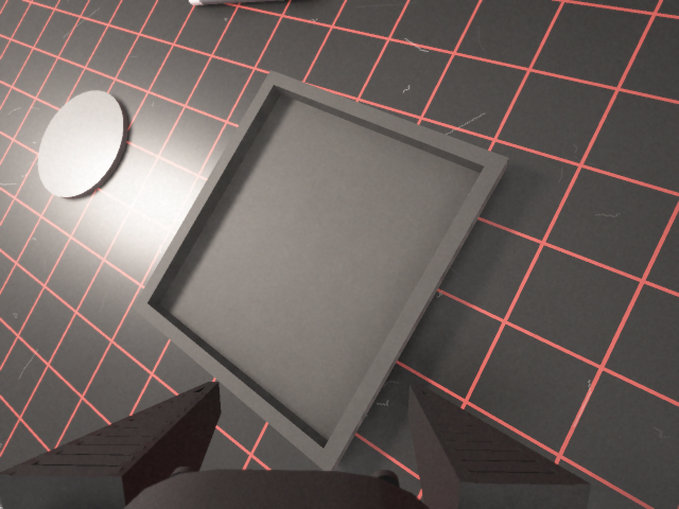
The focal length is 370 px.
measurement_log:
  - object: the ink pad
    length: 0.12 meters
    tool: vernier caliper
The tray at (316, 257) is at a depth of 0.2 meters.
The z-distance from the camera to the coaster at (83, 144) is 0.27 meters.
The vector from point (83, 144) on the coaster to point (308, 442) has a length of 0.26 meters.
